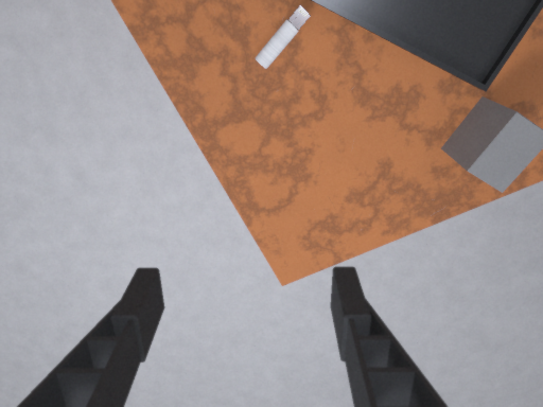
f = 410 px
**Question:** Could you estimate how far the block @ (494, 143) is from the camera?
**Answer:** approx. 34 centimetres

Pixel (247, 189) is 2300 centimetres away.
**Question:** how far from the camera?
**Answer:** That 2300 centimetres doesn't fit this picture. I'd estimate 42.1 centimetres.

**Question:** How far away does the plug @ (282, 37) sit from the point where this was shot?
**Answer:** approx. 34.8 centimetres

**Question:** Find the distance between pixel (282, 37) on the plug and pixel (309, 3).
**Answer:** approx. 3.6 centimetres

